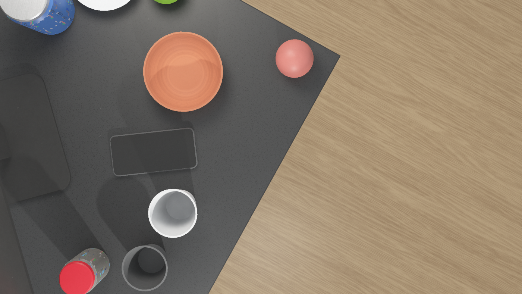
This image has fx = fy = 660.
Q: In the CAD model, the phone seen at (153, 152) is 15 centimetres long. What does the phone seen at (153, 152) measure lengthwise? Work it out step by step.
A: Physical size = 15.0 cm (given)
So the length is 15.0 cm.
